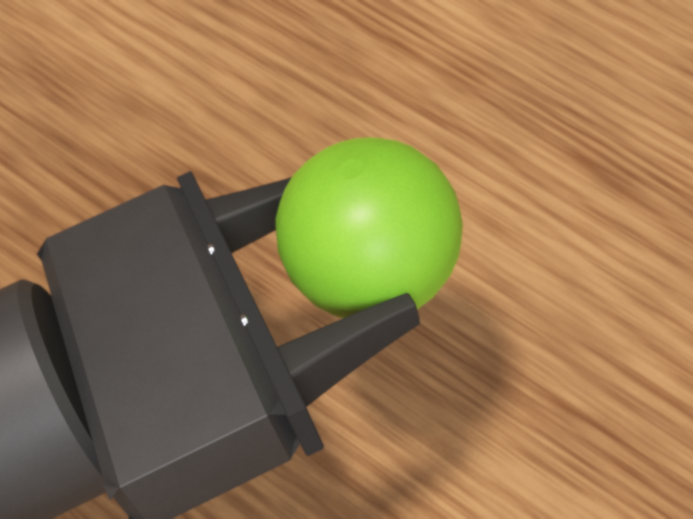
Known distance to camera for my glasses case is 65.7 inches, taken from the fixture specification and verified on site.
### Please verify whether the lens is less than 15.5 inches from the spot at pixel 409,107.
no

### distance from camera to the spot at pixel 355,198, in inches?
~11.9 inches

